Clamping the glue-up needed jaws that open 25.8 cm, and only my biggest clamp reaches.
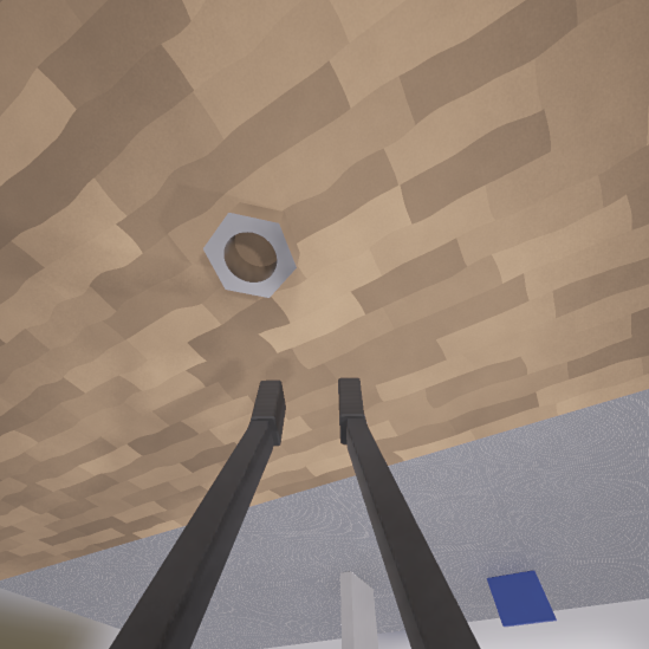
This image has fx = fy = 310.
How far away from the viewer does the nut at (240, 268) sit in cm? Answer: Roughly 13.5 cm
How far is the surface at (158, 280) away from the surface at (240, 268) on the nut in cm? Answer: Roughly 4.5 cm
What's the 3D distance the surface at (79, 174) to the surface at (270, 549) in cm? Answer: Roughly 290.5 cm
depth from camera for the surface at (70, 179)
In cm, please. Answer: Roughly 12.5 cm
